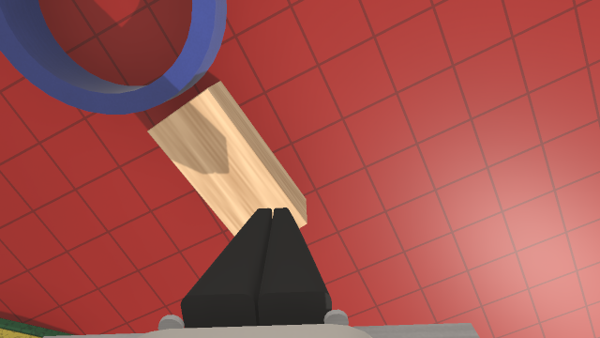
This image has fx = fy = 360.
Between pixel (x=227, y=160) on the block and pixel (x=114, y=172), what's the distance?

3 inches

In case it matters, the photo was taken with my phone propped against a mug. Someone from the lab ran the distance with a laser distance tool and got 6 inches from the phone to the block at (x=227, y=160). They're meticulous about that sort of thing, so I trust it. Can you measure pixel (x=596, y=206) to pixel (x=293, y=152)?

6 inches

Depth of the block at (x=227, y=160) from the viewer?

6 inches

